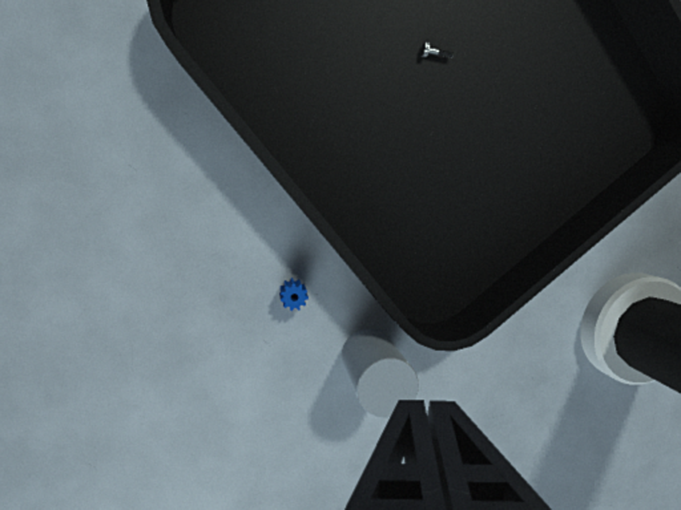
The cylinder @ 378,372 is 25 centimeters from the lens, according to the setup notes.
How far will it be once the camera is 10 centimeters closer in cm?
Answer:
15
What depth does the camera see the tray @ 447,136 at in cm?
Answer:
29
